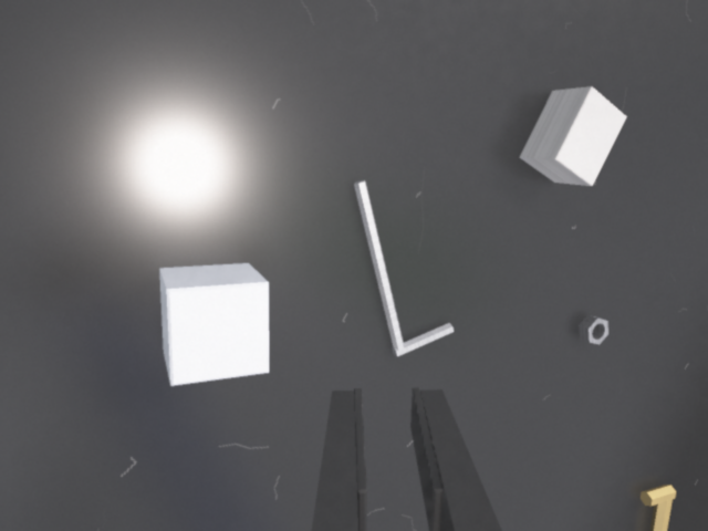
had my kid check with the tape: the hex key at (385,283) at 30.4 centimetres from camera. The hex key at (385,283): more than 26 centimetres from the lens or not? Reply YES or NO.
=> YES
